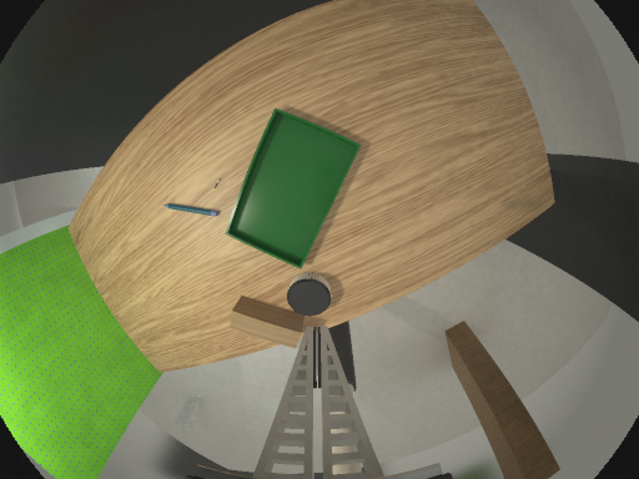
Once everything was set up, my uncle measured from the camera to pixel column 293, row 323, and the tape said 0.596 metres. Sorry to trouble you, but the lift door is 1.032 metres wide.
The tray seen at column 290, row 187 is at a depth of 0.538 metres.
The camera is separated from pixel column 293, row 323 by 0.596 metres.
